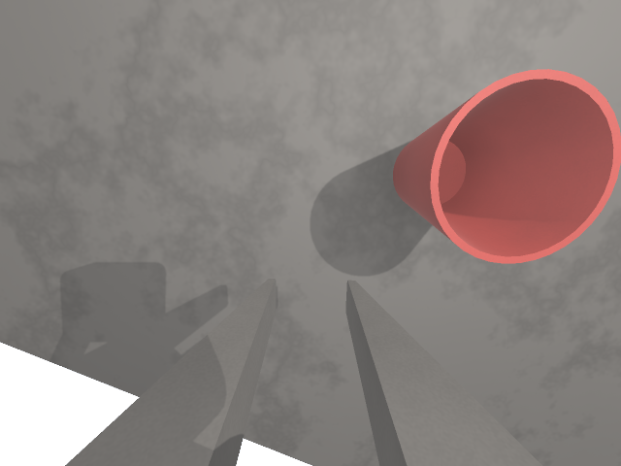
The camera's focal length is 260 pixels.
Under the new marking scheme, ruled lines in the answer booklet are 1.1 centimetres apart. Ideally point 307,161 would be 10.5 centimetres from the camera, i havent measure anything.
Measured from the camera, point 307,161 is 17.3 centimetres away.
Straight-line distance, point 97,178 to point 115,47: 8.1 centimetres.
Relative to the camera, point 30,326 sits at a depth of 20 centimetres.
